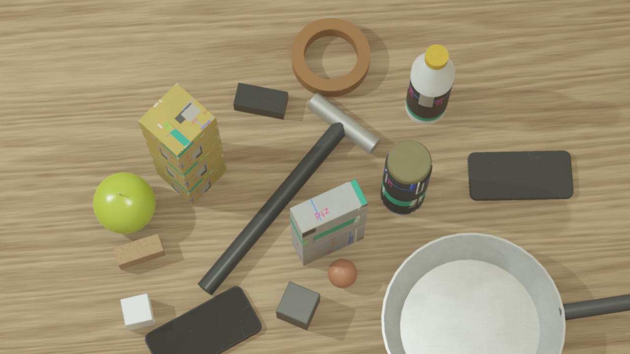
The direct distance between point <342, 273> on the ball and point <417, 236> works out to 0.13 meters.
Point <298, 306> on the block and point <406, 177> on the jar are 0.23 meters apart.
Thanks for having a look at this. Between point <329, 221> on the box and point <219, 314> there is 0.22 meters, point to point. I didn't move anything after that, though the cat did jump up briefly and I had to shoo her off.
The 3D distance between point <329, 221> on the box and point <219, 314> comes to 0.22 meters.
